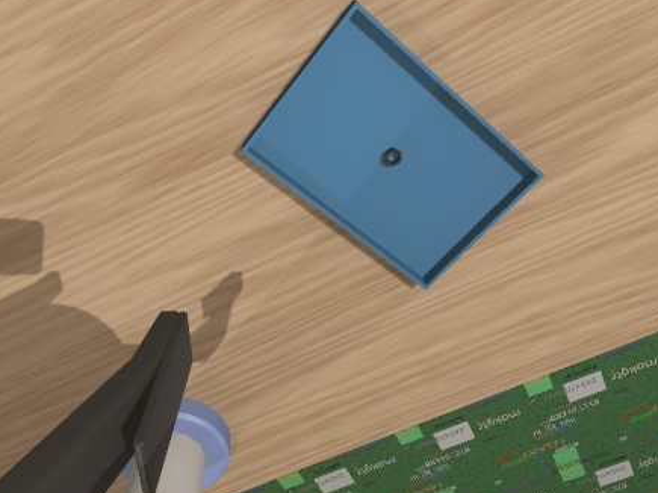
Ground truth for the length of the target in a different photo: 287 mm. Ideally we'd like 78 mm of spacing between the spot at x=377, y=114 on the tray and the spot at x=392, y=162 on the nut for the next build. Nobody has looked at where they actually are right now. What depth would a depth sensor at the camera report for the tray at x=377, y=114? 348 mm
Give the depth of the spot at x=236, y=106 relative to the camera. 343 mm
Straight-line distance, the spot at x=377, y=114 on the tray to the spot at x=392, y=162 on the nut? 31 mm
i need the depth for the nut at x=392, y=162 358 mm
